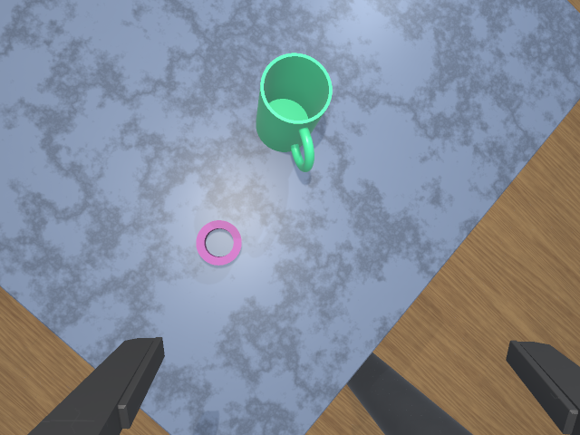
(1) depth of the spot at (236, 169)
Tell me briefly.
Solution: Somewhere near 17.7 inches.
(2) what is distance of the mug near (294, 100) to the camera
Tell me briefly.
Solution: 17.9 inches.
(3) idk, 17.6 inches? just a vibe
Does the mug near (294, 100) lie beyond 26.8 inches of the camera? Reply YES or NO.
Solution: NO
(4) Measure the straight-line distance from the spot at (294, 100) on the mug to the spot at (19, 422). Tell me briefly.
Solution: ~44.5 inches
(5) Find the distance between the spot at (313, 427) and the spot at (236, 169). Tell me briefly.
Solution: Somewhere around 36.9 inches.
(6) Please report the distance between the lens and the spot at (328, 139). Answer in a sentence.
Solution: It's roughly 18.3 inches from the lens.
